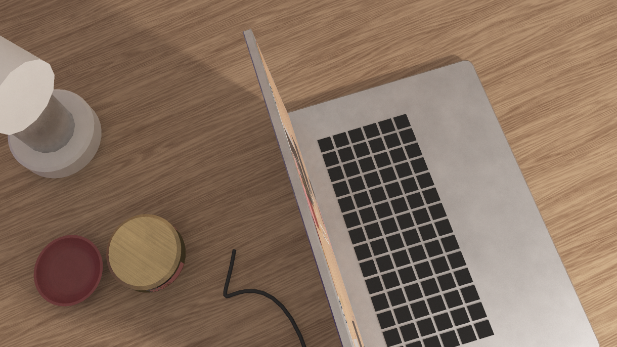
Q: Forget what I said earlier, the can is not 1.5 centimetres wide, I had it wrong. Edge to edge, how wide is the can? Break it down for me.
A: Distance ~ 67.7 cm
Endpoints: (109, 239), (182, 266)
Apparent span = sqrt((182 - 109)**2 + (266 - 239)**2) = 78 px
Focal length ~ 610 px
Physical span = distance * apparent span / focal length = 67.7 * 78 / 610 = 8.7 cm
